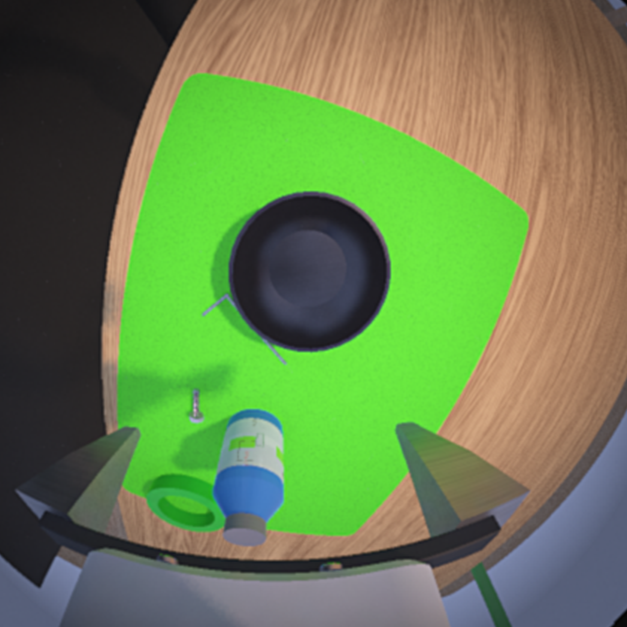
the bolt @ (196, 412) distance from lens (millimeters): 239
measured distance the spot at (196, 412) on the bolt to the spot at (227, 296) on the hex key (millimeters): 117
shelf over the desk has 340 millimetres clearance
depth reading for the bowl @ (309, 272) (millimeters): 218
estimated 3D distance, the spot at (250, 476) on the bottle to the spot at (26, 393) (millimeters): 637
